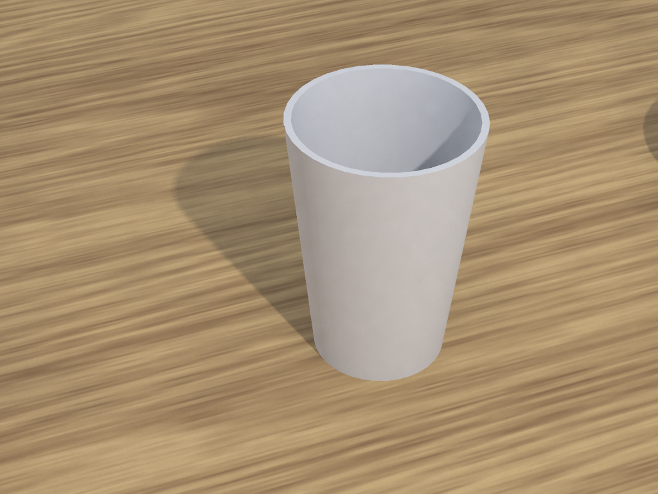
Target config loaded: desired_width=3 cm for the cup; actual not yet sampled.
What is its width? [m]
roughly 0.07 meters
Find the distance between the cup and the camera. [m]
roughly 0.552 meters
